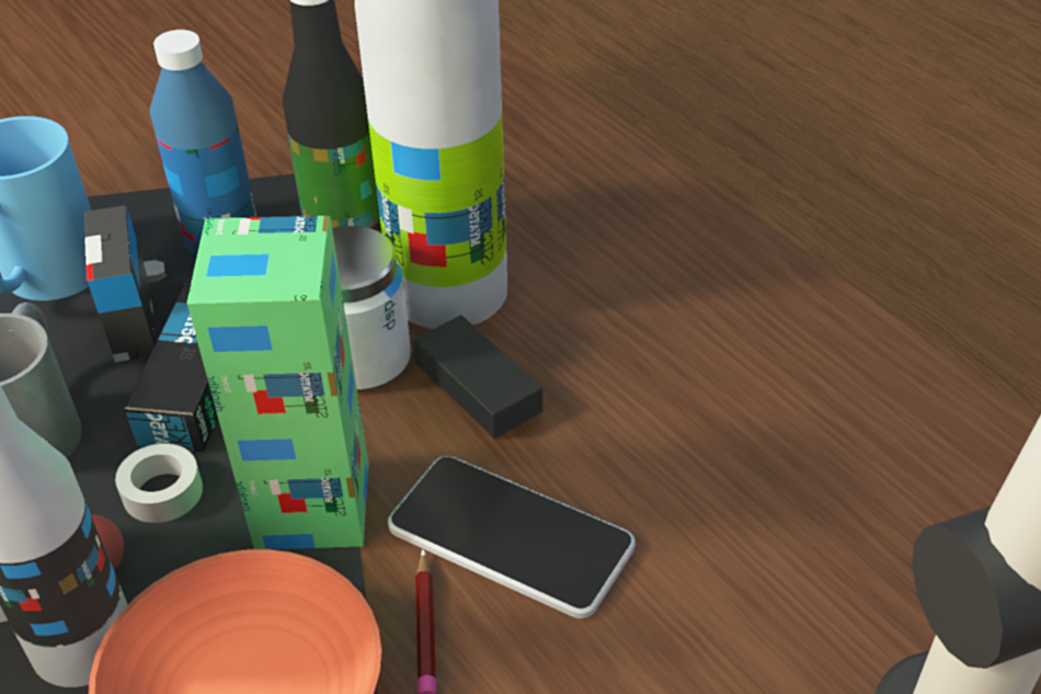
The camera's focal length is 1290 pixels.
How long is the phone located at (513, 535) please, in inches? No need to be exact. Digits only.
6
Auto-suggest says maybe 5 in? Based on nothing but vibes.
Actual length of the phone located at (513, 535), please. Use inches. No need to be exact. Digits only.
6
